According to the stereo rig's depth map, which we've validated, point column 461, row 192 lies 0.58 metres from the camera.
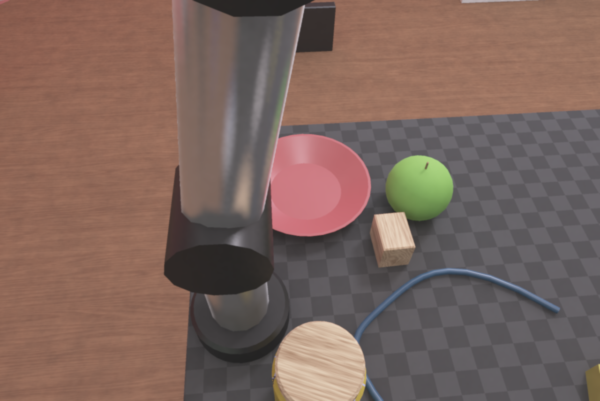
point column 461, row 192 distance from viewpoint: 0.58 metres
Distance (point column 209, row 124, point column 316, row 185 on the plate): 0.363 metres
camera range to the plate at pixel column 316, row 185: 0.578 metres
